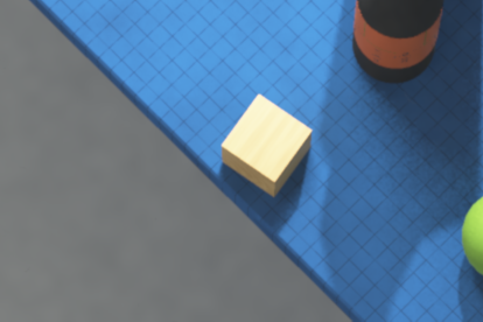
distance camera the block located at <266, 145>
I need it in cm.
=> 239 cm
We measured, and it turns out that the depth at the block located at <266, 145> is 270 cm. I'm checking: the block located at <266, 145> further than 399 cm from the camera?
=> No
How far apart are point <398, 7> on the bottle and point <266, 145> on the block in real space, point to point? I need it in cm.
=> 18 cm
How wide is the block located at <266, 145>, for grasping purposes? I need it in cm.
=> 6 cm
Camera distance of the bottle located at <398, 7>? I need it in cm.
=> 260 cm
